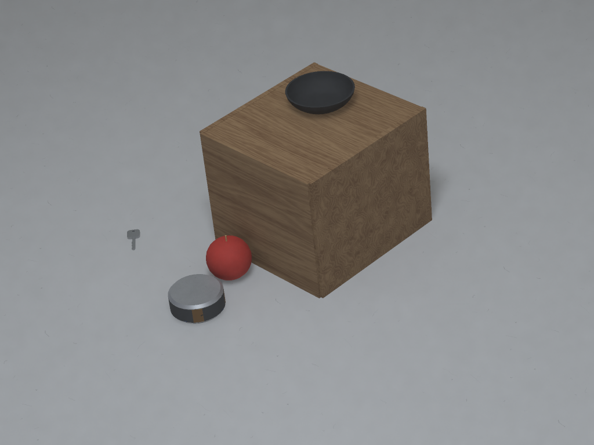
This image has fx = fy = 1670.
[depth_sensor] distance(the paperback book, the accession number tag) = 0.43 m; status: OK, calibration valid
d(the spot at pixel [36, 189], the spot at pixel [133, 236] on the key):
0.24 m
